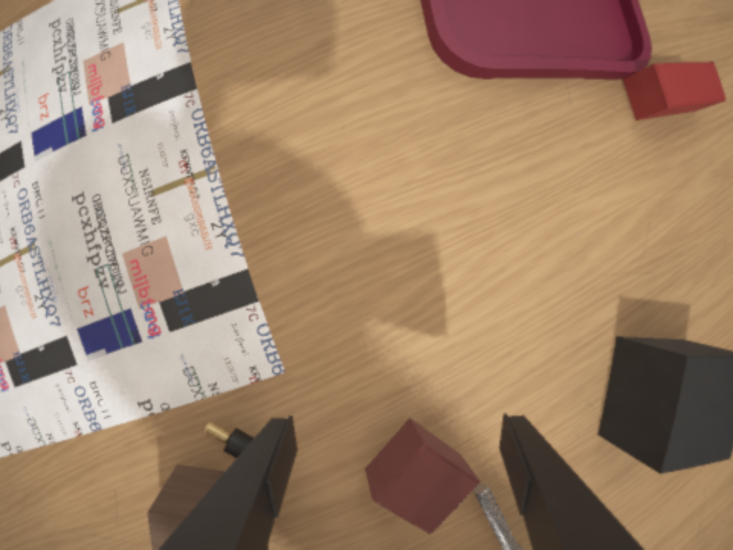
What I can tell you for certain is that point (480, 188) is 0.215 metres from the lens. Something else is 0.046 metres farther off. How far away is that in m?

That comes to 0.261 metres.

